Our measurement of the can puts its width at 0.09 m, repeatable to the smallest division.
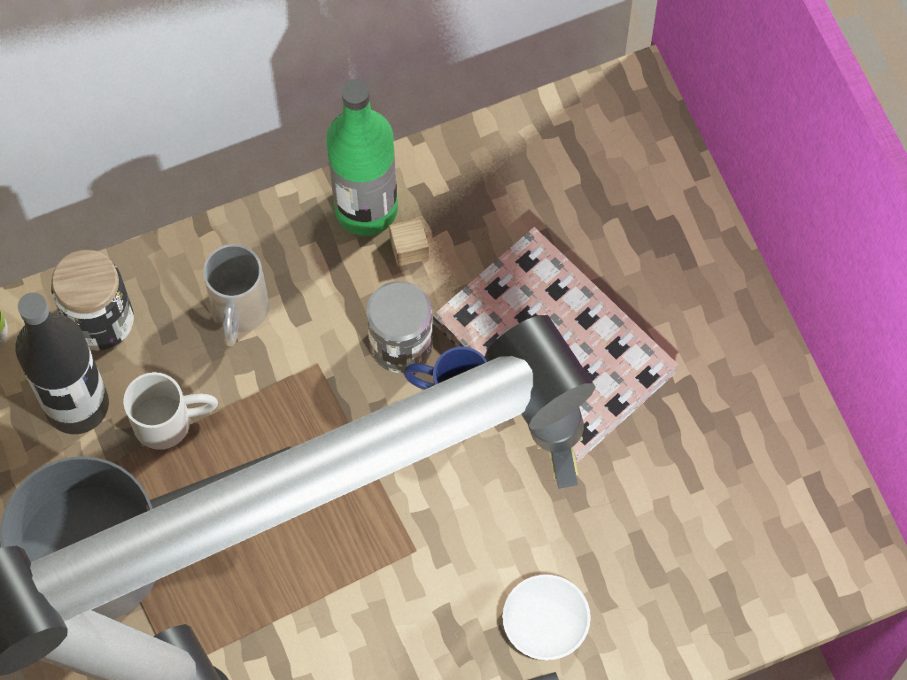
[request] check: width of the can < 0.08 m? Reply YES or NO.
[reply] NO
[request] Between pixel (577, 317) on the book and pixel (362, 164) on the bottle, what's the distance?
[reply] 0.4 m
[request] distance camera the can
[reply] 3.33 m
